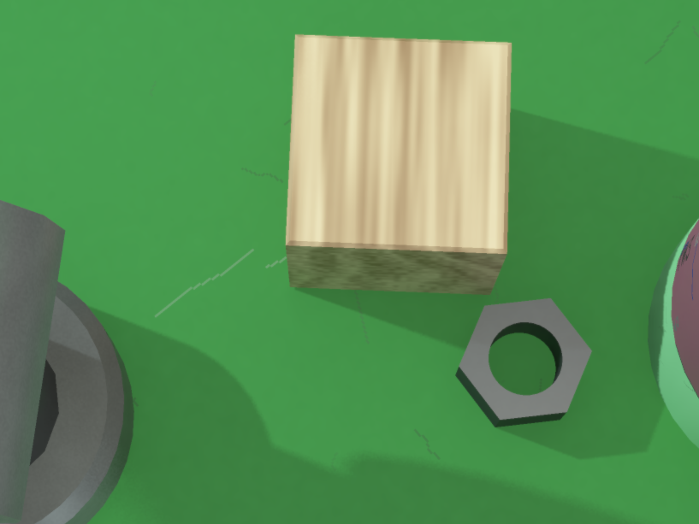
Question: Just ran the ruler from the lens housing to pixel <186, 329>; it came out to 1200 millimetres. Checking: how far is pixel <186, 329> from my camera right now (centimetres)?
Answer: 120 centimetres.

